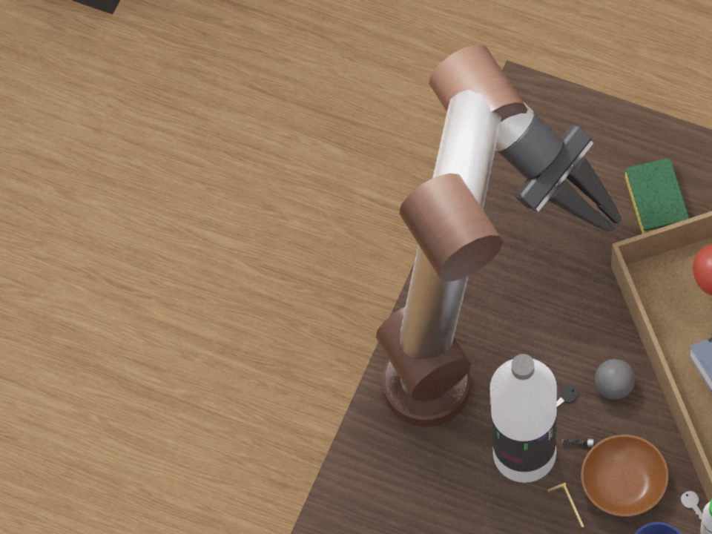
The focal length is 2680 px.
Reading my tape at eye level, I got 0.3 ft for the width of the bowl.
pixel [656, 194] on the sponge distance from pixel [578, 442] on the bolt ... 1 ft
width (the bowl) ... 0.3 ft
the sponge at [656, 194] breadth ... 0.2 ft
